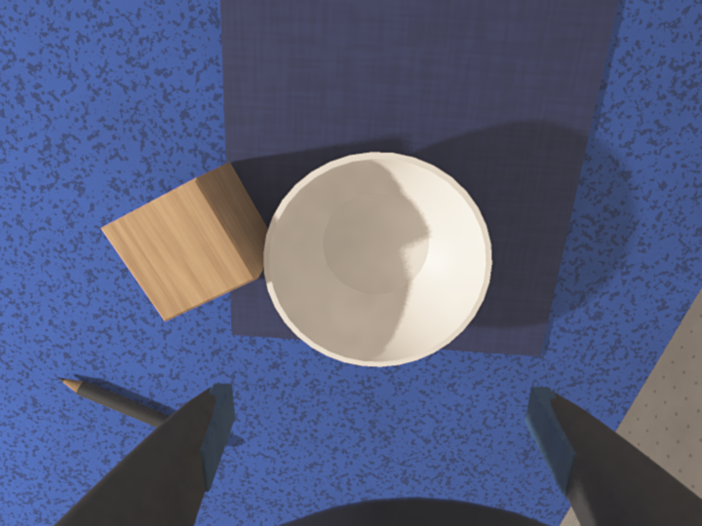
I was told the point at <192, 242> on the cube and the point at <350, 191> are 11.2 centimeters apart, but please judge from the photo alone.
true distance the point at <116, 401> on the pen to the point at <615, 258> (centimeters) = 33.7
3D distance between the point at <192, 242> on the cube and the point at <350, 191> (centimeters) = 9
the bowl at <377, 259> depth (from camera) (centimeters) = 28.3
